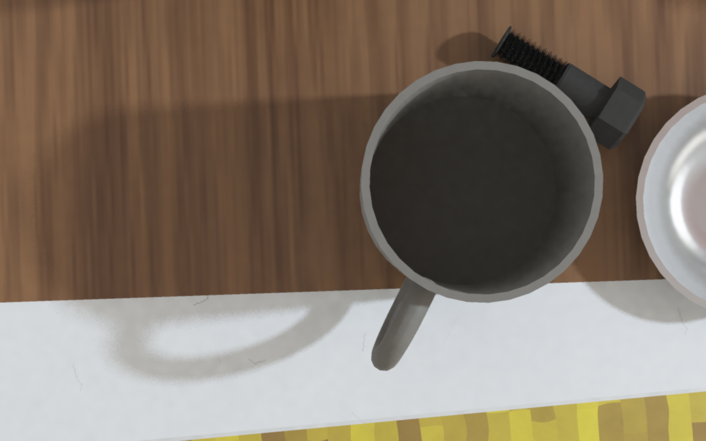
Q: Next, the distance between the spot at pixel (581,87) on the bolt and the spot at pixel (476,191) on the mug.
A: Estimated: 62 mm.
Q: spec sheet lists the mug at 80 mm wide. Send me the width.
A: 80 mm
